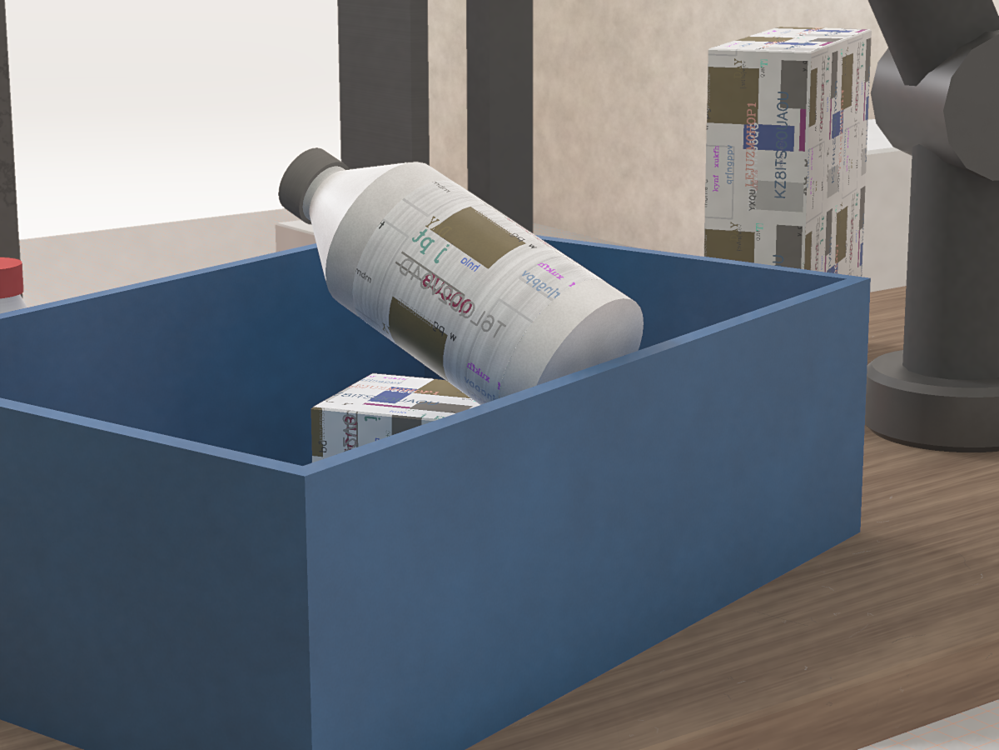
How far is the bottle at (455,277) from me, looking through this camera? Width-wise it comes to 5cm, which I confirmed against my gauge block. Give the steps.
Real span ~ 5.0 cm (as stated)
Edge pixels: (402, 348), (495, 209)
Span in the image = sqrt((495 - 402)**2 + (348 - 209)**2) = 167 px
Focal length ~ 2090 px
Distance from the camera = focal length * real span / span in the image = 2090 * 5.0 / 167 = 62.6 cm
